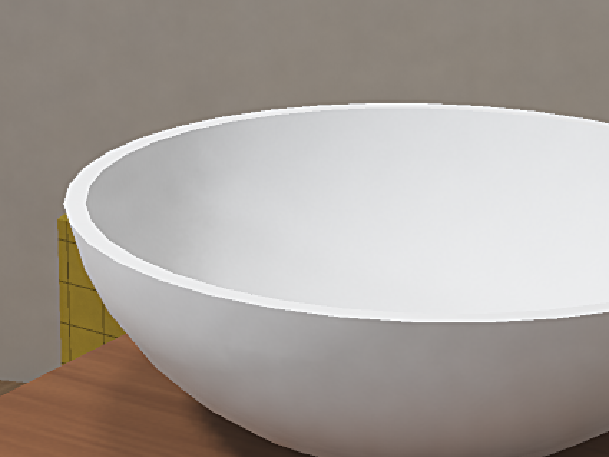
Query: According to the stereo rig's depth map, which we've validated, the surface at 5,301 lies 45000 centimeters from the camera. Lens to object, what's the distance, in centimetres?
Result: 45000 centimeters can't be right. It looks like about 336.3 centimeters.
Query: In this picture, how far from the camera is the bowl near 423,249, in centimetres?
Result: 35.5 centimeters
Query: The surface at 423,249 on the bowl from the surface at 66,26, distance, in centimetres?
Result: 288.7 centimeters
